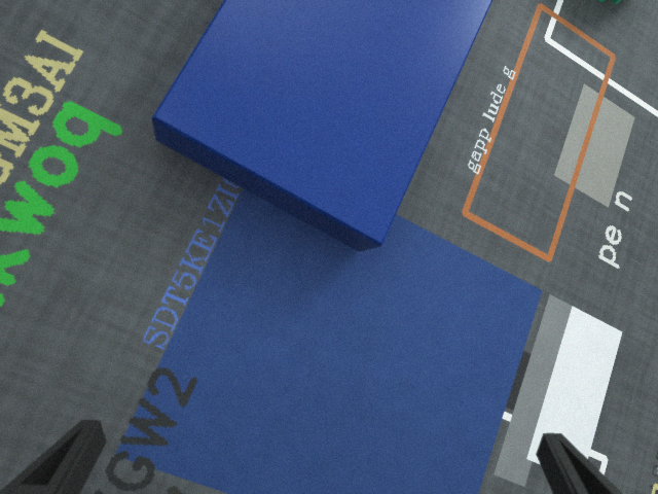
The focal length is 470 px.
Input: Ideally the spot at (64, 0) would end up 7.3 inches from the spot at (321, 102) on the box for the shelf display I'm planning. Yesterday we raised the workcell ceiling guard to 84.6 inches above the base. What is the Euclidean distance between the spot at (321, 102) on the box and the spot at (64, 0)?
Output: The 3D distance between the spot at (321, 102) on the box and the spot at (64, 0) comes to 3.6 inches.
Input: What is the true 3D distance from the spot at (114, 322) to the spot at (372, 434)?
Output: The vector from the spot at (114, 322) to the spot at (372, 434) has a length of 3.8 inches.
